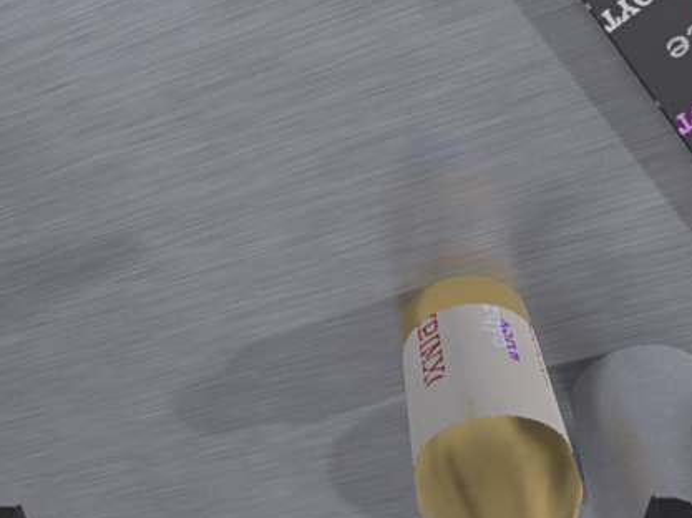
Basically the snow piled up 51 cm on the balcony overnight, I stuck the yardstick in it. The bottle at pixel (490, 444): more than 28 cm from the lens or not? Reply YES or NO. NO
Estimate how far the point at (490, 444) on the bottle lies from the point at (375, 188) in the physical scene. Close to 9 cm.
